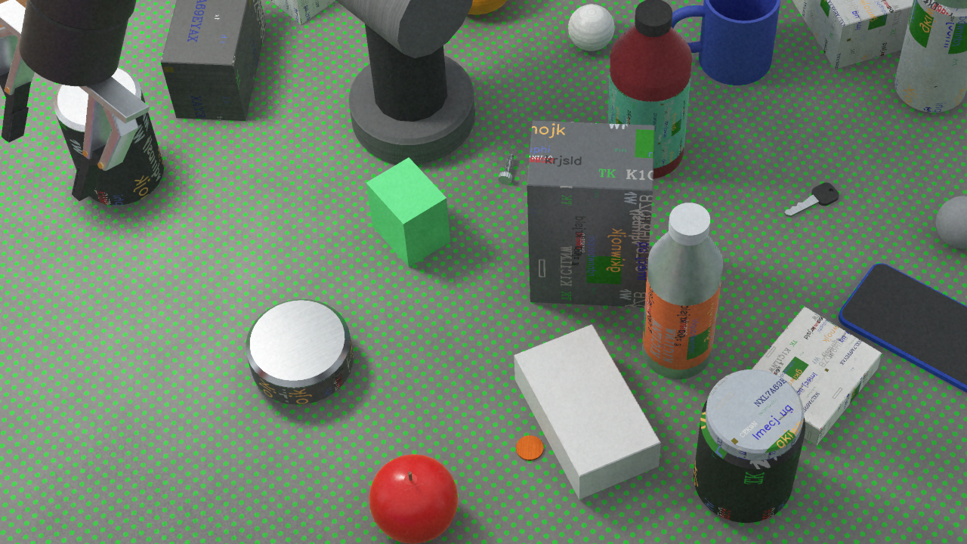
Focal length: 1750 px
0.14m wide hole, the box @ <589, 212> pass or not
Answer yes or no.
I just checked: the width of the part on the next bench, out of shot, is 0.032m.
yes
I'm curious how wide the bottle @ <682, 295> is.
approximately 0.06m
